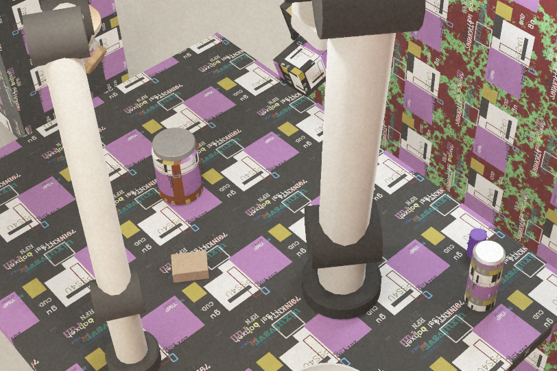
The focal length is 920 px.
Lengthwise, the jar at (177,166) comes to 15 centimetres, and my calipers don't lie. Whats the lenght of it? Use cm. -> 15
